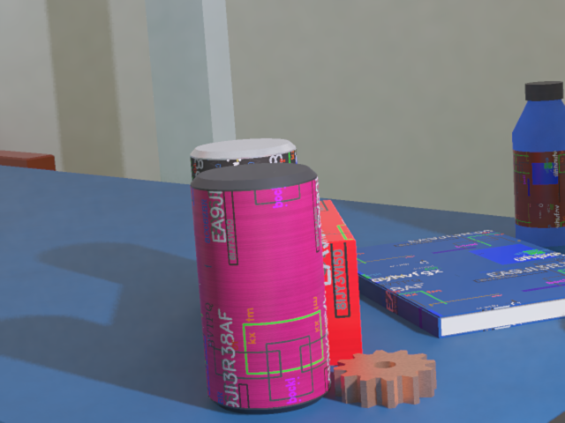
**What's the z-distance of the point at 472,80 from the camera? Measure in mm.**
In camera coordinates, the point at 472,80 has a depth of 3441 mm.

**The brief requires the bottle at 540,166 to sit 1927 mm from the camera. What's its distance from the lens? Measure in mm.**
Relative to the camera, the bottle at 540,166 sits at a depth of 950 mm.

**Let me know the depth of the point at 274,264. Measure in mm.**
The point at 274,264 sits 603 mm from the camera.

